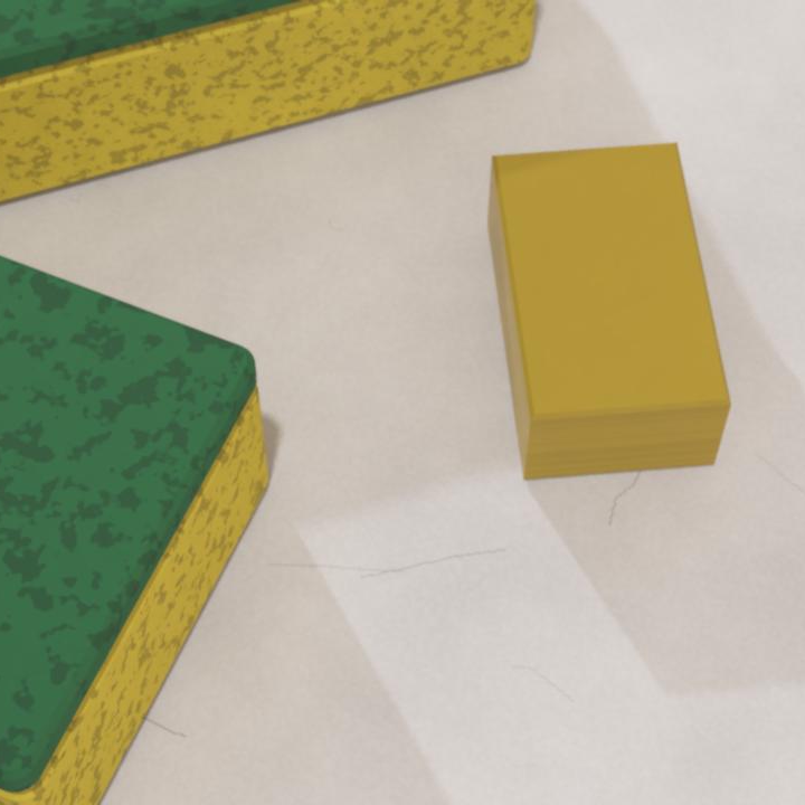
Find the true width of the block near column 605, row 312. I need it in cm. 3.1 cm
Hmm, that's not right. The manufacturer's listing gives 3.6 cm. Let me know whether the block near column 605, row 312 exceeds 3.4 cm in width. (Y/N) Y
